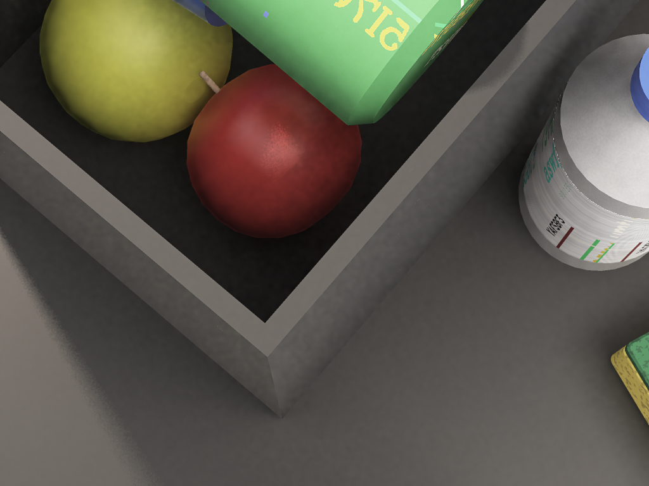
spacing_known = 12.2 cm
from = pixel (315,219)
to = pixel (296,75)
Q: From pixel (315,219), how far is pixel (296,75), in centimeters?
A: 12.2 cm
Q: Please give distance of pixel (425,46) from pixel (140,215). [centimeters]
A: 24.4 cm
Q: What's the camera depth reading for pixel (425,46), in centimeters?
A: 48.9 cm
